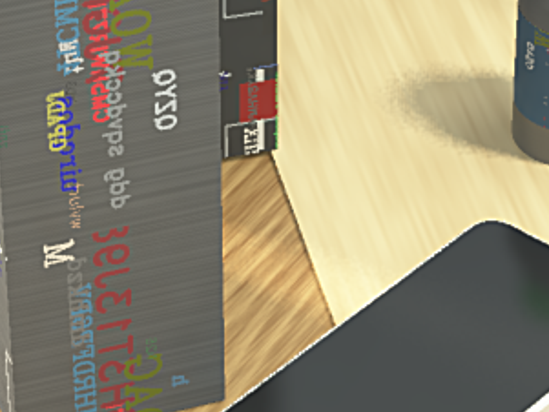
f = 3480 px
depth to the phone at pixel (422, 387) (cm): 107.3
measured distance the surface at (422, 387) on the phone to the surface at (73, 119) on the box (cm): 15
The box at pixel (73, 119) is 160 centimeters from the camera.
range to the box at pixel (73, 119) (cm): 160
